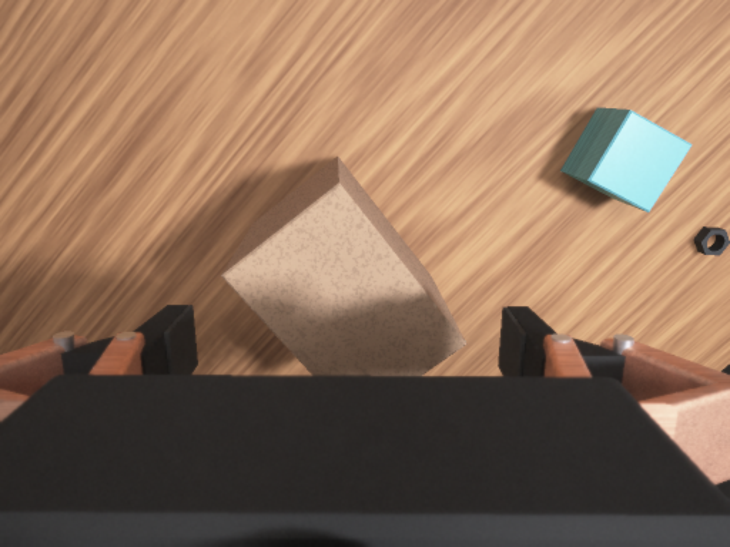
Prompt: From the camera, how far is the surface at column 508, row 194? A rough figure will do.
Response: It's 11 inches away.

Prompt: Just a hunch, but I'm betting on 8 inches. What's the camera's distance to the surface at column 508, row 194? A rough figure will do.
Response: Its depth is about 11 inches.

